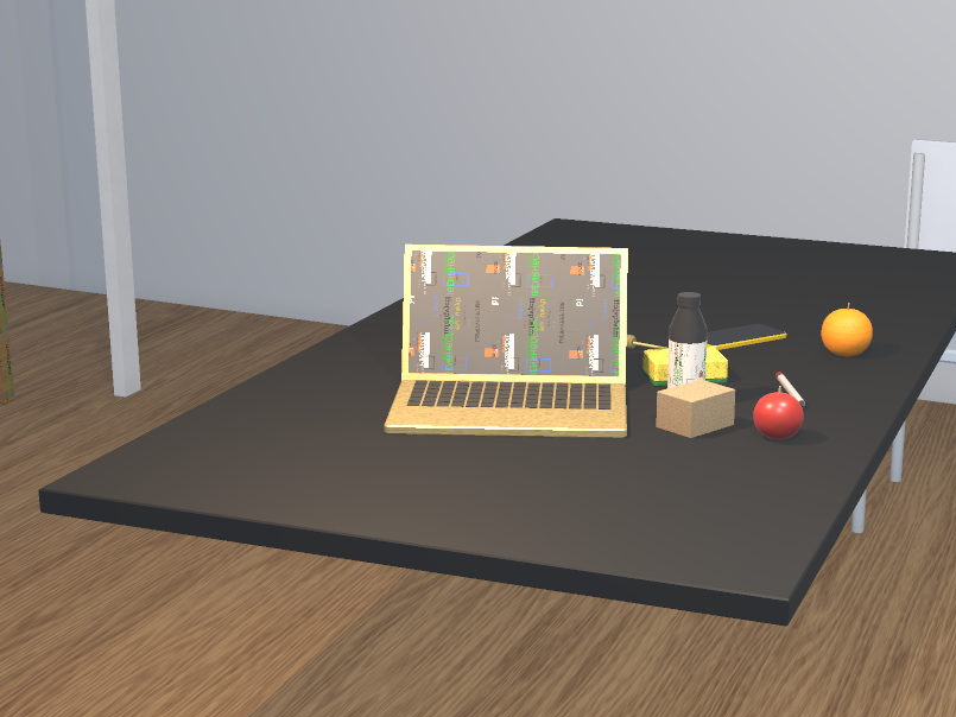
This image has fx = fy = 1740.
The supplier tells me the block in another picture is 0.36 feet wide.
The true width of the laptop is 1 foot.
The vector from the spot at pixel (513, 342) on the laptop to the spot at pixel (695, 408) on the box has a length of 1 foot.
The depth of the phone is 9 feet.
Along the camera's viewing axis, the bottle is 7 feet out.
